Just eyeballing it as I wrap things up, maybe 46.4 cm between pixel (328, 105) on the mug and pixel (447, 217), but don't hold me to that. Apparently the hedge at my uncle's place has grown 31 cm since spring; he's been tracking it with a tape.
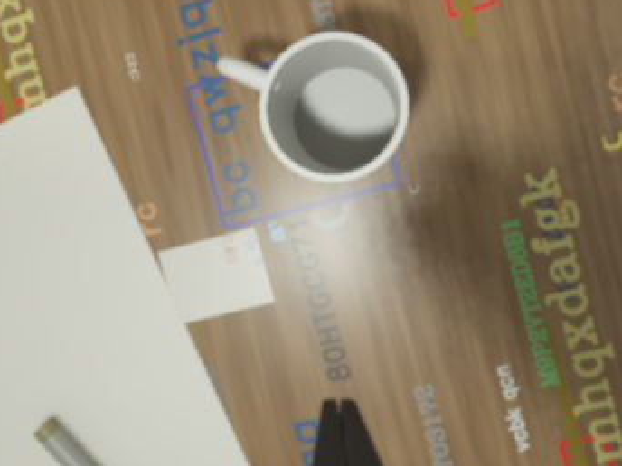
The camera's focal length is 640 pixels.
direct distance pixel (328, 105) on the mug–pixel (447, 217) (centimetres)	10.4
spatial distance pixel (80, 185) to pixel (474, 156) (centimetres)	26.3
